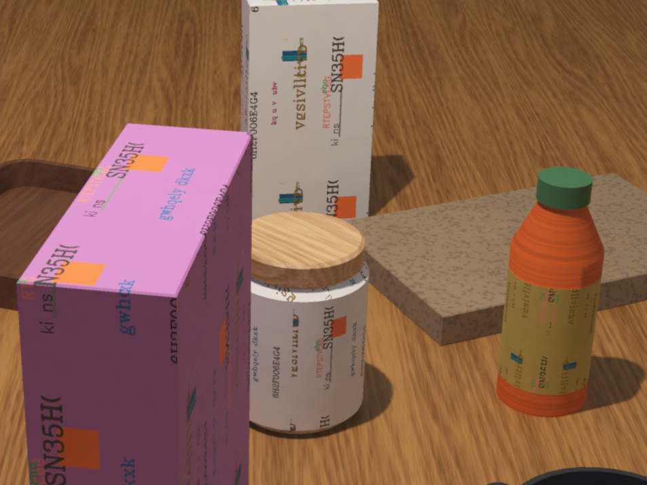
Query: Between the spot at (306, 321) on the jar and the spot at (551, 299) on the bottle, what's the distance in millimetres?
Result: 138 millimeters
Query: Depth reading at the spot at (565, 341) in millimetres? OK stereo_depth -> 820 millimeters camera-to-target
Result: 820 millimeters
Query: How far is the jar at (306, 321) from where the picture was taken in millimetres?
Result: 779 millimeters
